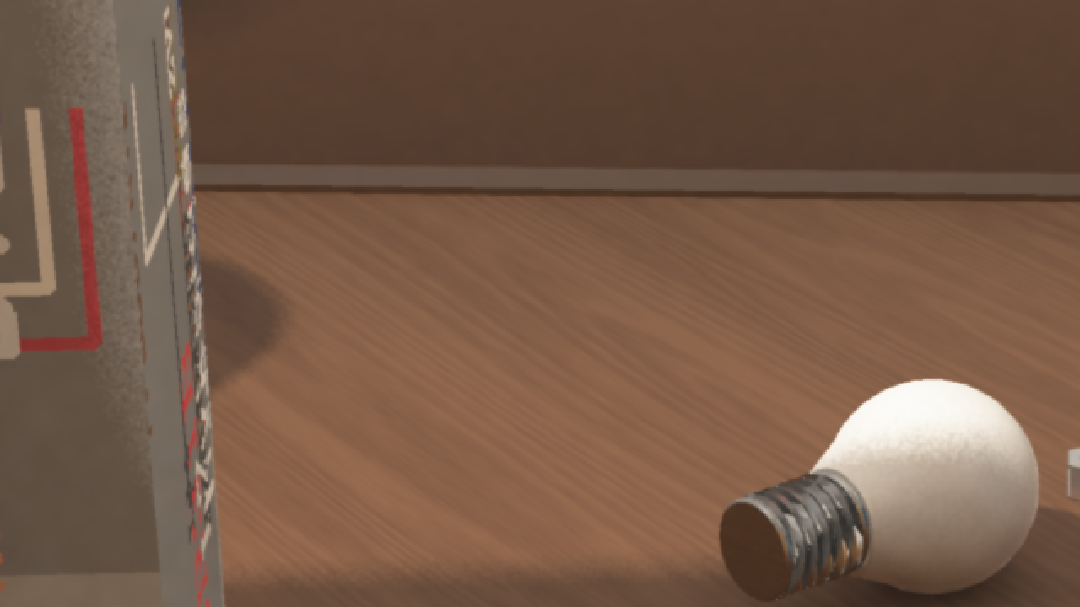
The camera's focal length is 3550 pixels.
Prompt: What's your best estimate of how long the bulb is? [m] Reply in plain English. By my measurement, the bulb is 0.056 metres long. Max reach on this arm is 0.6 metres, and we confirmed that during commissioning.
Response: 0.056 metres end to end.

